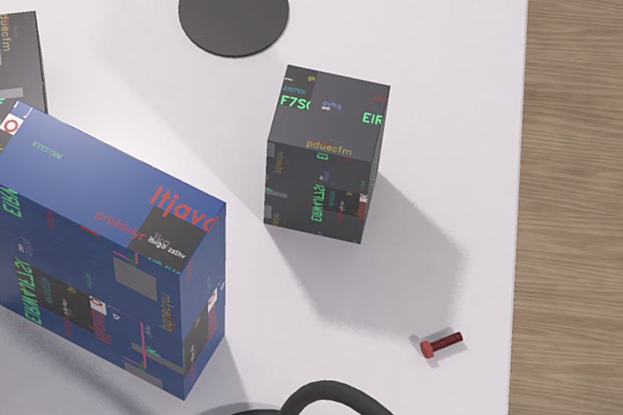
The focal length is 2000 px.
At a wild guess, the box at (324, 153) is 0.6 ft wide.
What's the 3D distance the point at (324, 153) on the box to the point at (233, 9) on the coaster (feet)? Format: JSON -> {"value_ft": 0.8}
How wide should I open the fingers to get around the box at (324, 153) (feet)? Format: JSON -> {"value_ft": 0.3}
